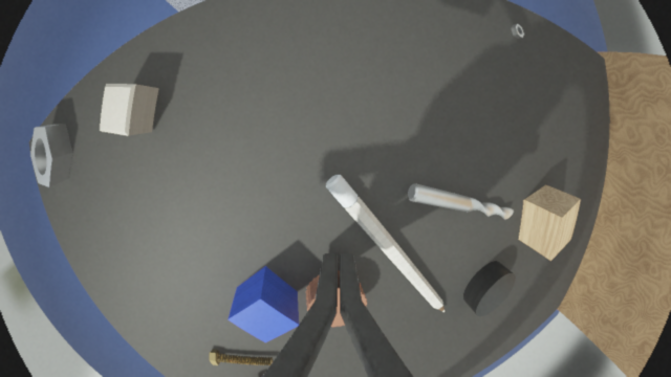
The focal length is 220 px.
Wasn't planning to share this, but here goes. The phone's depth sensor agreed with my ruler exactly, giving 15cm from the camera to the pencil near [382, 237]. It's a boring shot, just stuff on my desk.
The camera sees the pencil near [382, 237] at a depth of 15cm.
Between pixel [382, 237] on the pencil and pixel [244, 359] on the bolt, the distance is 20cm.
